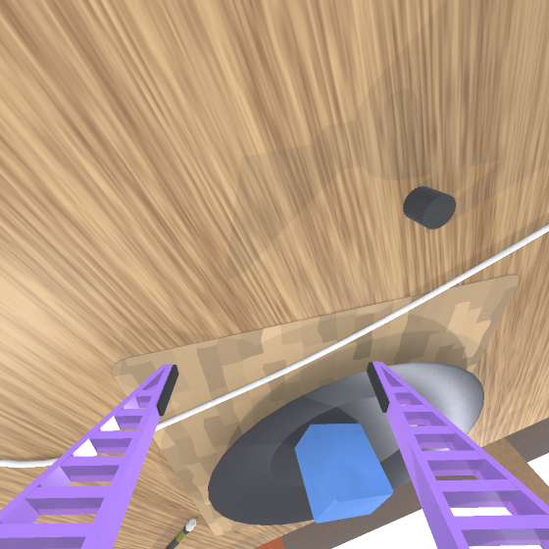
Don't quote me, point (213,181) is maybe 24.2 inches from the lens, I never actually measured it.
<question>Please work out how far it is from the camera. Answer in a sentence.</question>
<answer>The range from the camera to point (213,181) is 4.5 inches.</answer>
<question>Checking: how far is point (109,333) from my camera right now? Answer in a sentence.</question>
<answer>Point (109,333) sits 5.6 inches from the camera.</answer>
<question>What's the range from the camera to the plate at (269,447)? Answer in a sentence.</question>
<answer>In camera coordinates, the plate at (269,447) has a depth of 8.9 inches.</answer>
